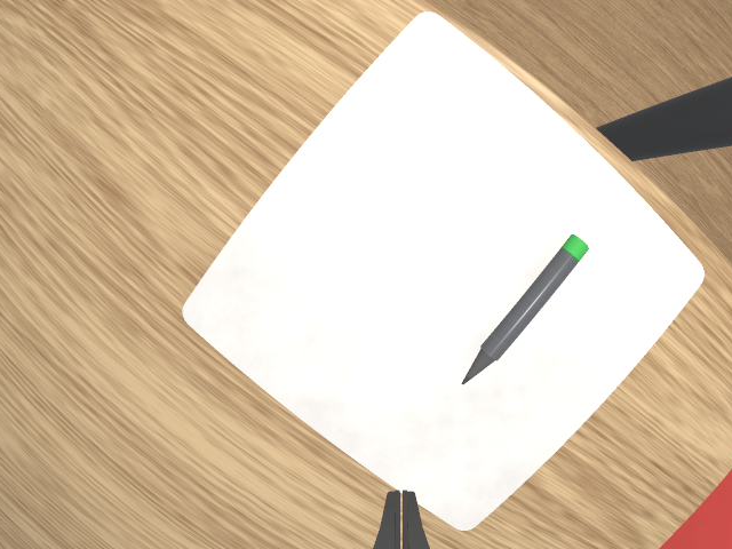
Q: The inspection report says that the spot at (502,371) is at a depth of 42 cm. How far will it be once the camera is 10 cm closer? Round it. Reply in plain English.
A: It works out to 32 cm.
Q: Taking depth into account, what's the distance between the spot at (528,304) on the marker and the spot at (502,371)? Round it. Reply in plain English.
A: The vector from the spot at (528,304) on the marker to the spot at (502,371) has a length of 7 cm.
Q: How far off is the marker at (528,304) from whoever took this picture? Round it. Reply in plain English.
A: Relative to the camera, the marker at (528,304) sits at a depth of 39 cm.
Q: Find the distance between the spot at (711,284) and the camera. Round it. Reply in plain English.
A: The camera sees the spot at (711,284) at a depth of 39 cm.
